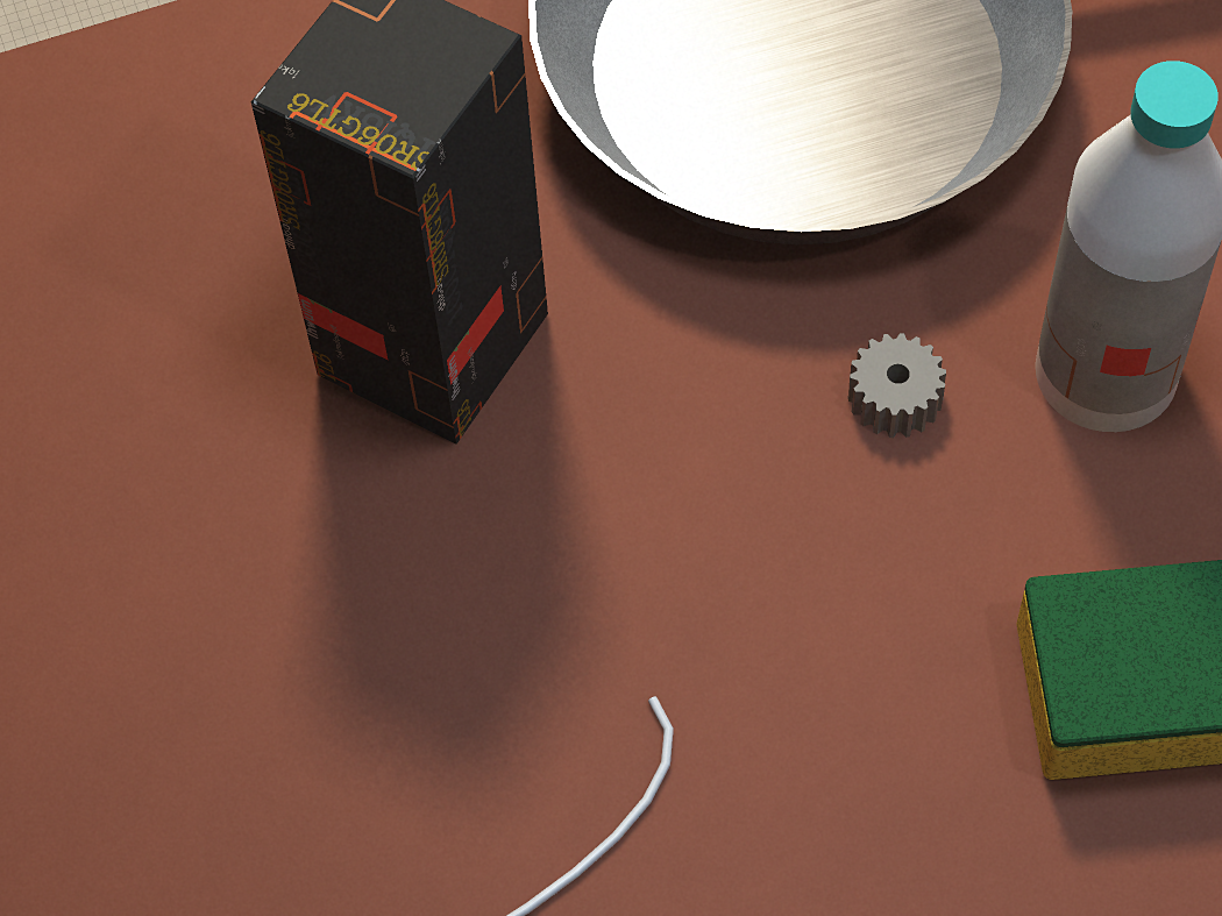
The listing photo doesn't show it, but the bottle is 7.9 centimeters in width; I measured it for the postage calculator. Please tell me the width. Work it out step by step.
Physical size = 7.9 cm (as stated)
Answer: 7.9 cm
